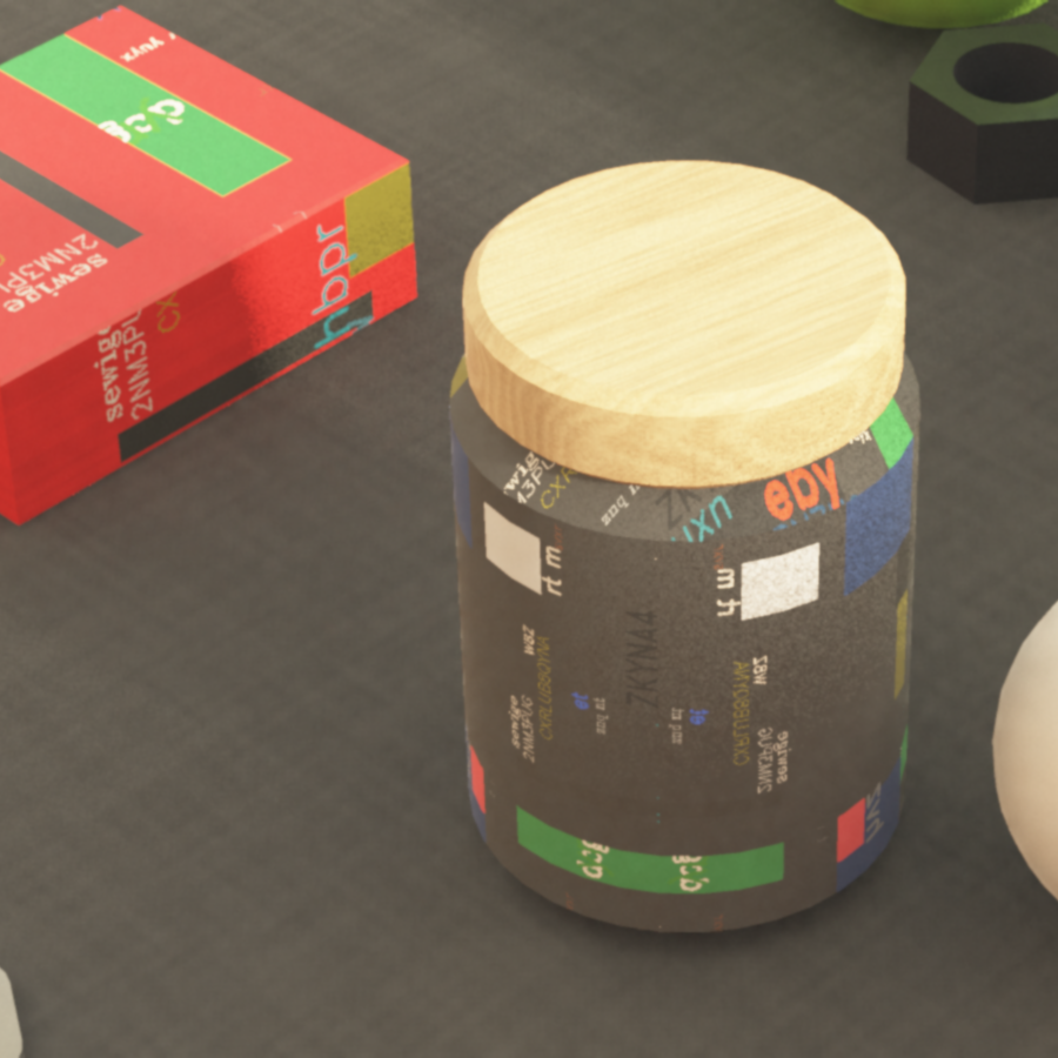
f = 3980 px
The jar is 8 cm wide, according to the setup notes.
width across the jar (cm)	8
